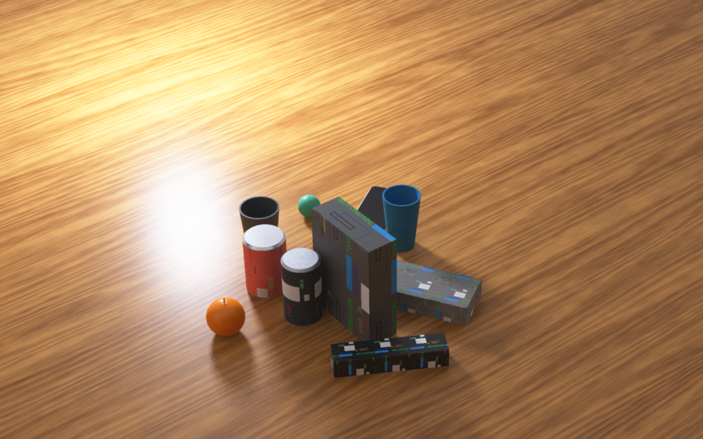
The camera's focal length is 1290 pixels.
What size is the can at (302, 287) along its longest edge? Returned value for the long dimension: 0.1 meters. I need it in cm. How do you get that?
Real size ≈ 10.0 cm, as given
So the length is 10.0 cm.
